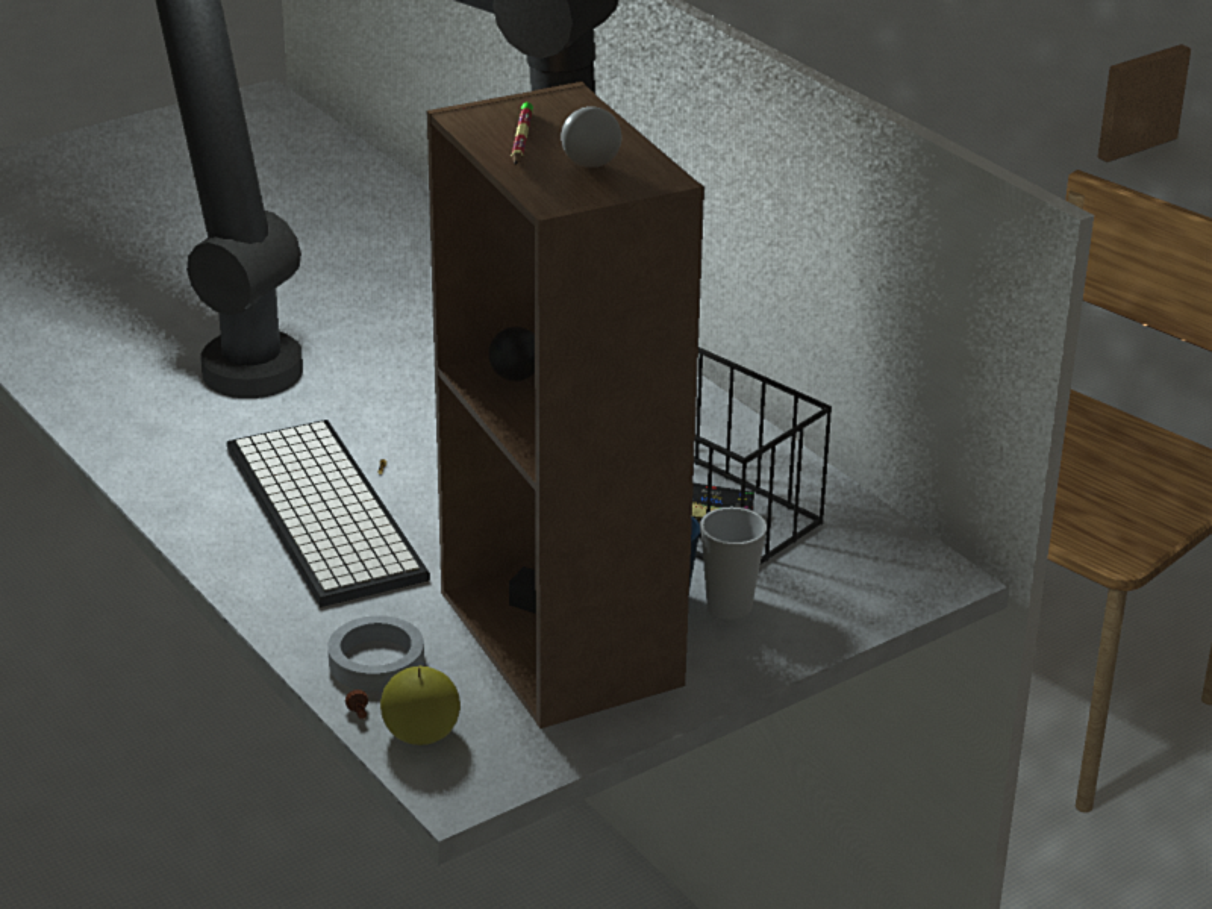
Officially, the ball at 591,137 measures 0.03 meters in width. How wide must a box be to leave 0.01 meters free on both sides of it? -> That would be 0.05 meters.
